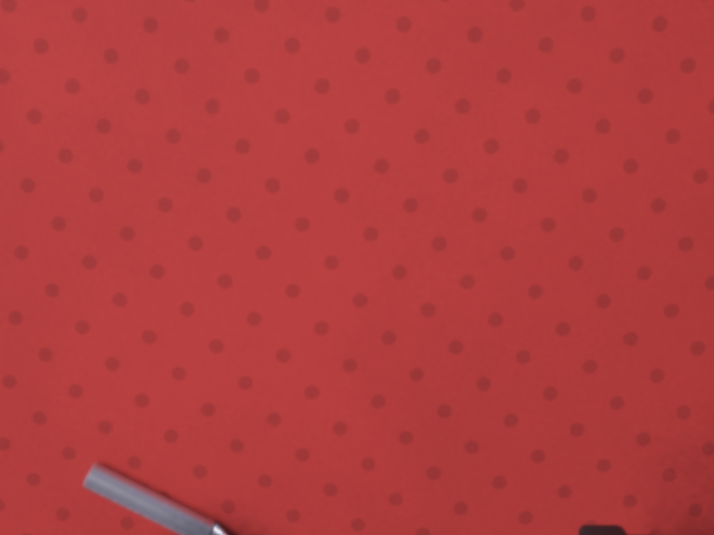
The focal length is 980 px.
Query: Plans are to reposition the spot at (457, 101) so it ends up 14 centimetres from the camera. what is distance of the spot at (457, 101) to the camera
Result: Maybe 18 centimetres.
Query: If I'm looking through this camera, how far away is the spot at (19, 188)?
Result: About 18 centimetres.
